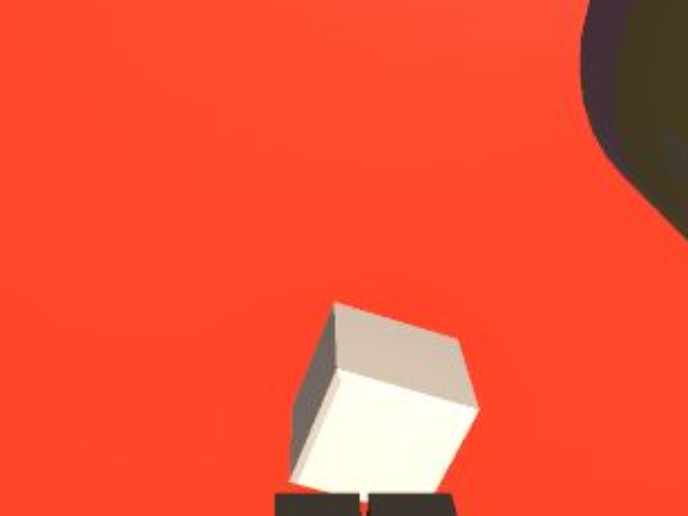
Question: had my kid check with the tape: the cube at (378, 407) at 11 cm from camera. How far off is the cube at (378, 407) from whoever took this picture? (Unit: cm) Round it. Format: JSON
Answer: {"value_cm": 11}

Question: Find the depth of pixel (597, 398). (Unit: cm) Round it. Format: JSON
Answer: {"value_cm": 14}

